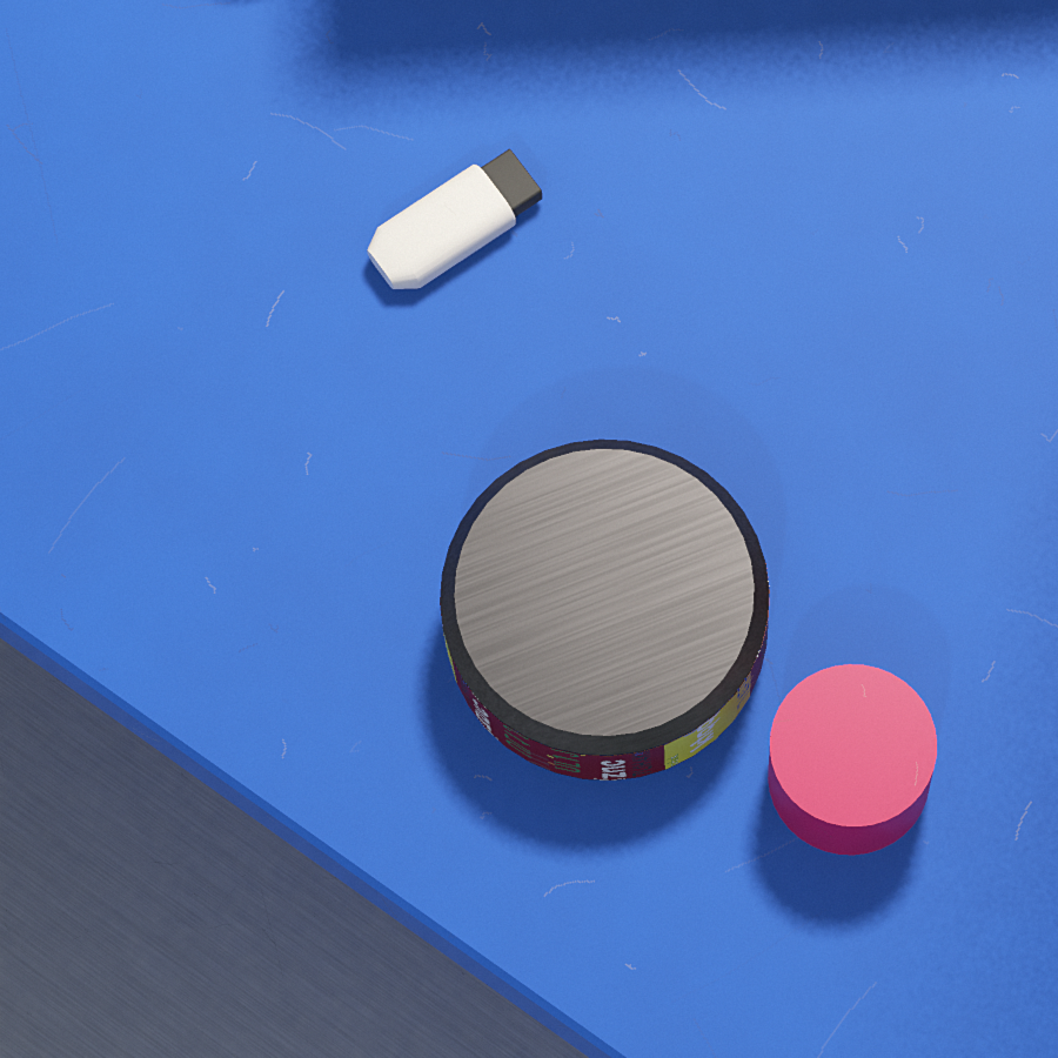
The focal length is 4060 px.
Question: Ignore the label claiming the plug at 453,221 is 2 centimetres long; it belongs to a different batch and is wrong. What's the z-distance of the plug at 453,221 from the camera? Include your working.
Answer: Actual span ≈ 4.9 cm
Edge pixels: (379, 270), (527, 172)
Apparent span = sqrt((527 - 379)^2 + (270 - 172)^2) = 178 px
Distance = focal length * actual span / apparent span = 4060 * 4.9 / 178 = 111.8 cm
